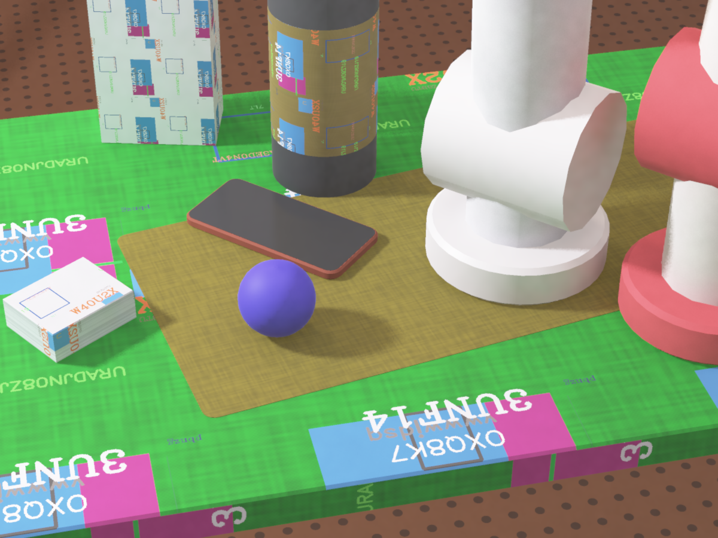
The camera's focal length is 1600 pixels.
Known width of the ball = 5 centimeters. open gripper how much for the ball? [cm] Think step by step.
Physical size ≈ 5.0 cm (given)
Answer: 5.0 cm
